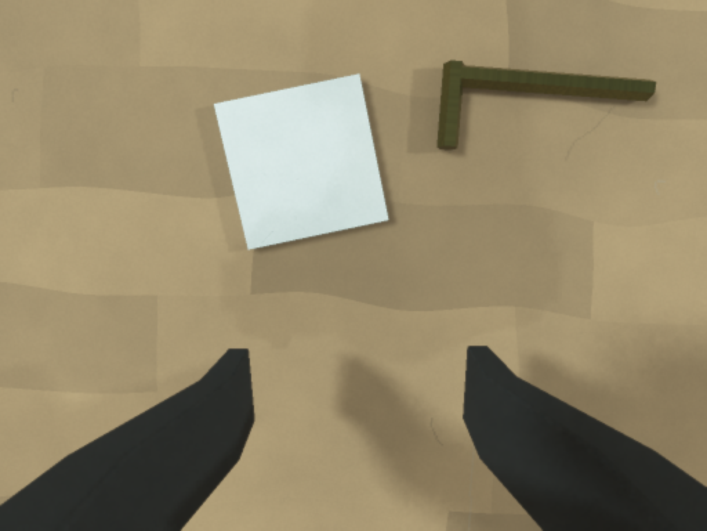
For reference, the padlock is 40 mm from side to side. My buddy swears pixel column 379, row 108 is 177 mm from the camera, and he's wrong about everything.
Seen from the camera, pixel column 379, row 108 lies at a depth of 137 mm.
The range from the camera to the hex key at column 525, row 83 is 132 mm.
